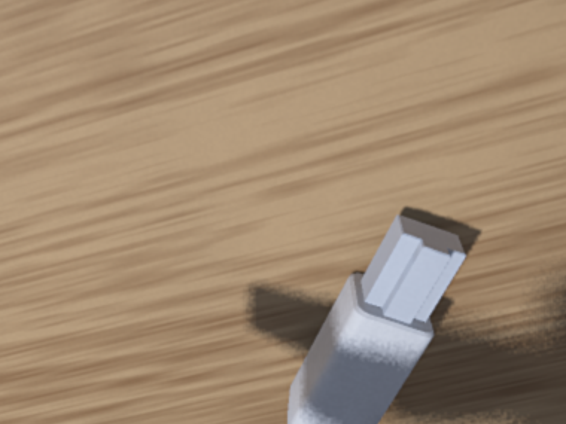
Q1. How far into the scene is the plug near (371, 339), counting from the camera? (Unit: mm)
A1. 141

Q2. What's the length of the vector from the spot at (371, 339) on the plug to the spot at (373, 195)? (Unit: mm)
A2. 25

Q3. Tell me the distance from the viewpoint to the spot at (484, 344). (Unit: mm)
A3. 158

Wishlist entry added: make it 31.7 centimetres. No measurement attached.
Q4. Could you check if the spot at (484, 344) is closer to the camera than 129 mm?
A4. No

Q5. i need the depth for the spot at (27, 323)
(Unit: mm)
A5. 155

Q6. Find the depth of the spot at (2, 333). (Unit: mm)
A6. 156

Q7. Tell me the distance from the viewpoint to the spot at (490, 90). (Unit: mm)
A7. 133

